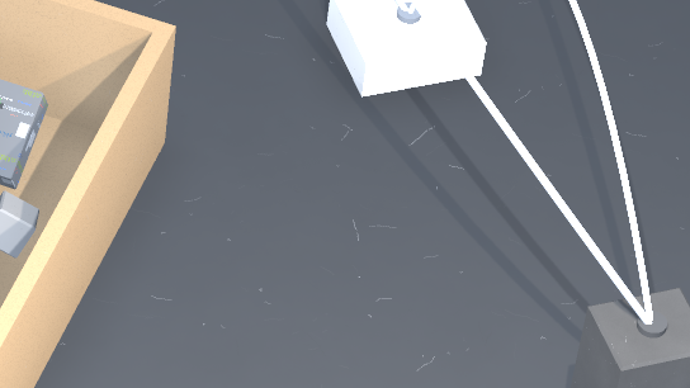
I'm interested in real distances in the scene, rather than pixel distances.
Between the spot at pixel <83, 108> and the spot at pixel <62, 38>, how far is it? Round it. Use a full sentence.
From the spot at pixel <62, 38> to the spot at pixel <83, 108> it is 7 cm.
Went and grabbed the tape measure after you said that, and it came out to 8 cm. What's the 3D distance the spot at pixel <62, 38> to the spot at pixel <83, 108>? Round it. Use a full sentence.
Measured in 3D, the distance from the spot at pixel <62, 38> to the spot at pixel <83, 108> is 8 cm.
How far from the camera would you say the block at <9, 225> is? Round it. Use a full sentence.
In camera coordinates, the block at <9, 225> has a depth of 336 cm.
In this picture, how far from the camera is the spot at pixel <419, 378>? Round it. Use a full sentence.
Along the camera's viewing axis, the spot at pixel <419, 378> is 342 cm out.
